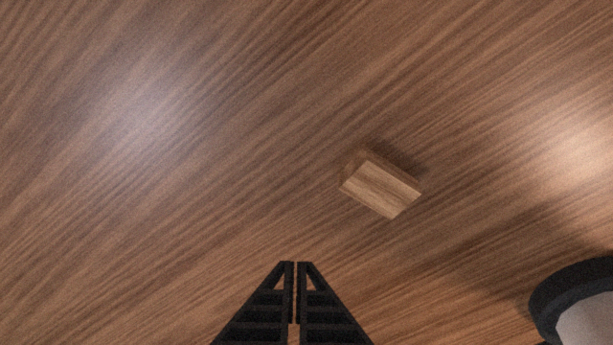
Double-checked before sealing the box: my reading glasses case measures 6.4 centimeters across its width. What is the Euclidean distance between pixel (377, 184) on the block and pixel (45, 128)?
19 centimeters.
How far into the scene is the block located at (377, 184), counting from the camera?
24.9 centimeters.
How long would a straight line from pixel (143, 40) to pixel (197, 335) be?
25.6 centimeters.
